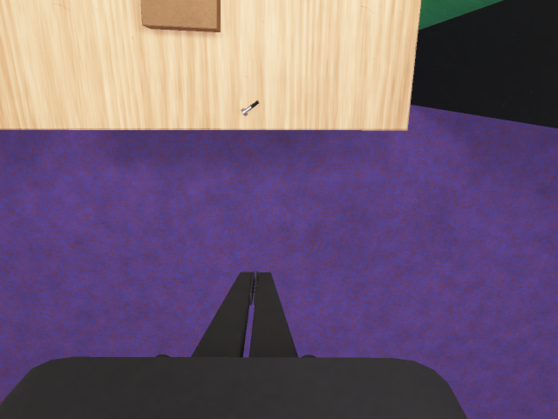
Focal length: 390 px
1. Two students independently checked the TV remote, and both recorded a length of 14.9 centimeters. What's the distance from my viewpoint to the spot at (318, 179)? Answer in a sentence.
The camera depth at the spot at (318, 179) is 124.6 centimeters.
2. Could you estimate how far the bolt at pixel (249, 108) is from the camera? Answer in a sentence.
The distance between the lens and the bolt at pixel (249, 108) is 43.5 centimeters.
